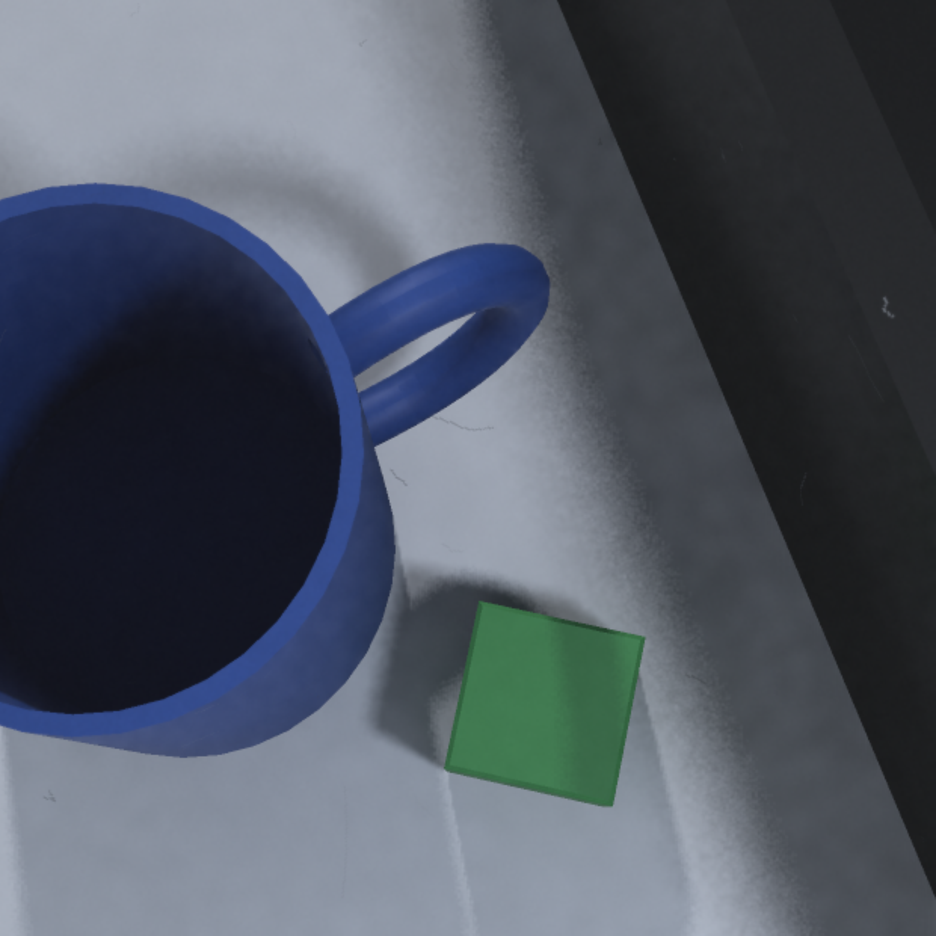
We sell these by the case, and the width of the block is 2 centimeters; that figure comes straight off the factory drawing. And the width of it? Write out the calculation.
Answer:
Actual span ≈ 2.0 cm (from the question)
No estimate is needed, so the answer is 2.0 cm.
